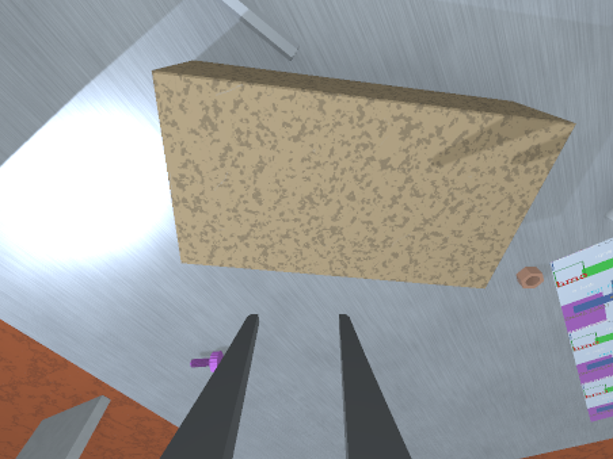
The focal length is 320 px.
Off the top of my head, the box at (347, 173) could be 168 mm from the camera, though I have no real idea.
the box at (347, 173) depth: 153 mm
